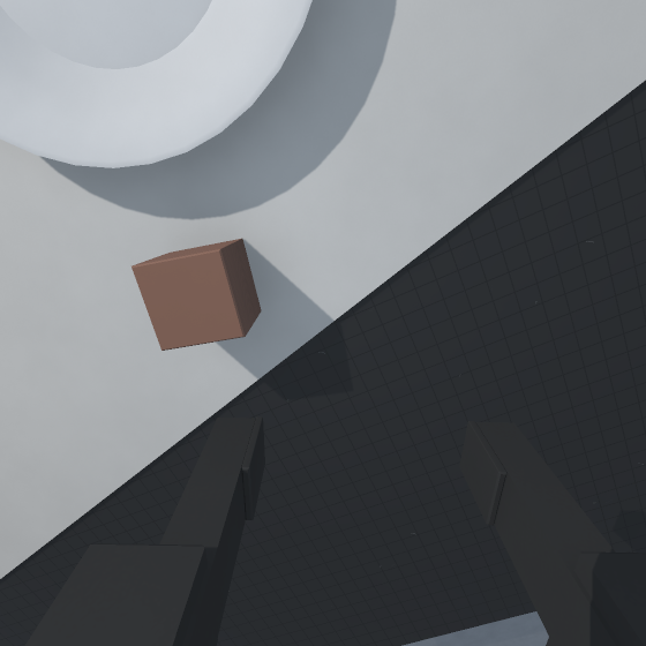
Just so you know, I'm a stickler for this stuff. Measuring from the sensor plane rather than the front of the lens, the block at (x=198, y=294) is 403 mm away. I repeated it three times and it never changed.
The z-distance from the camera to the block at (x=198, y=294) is 403 mm.
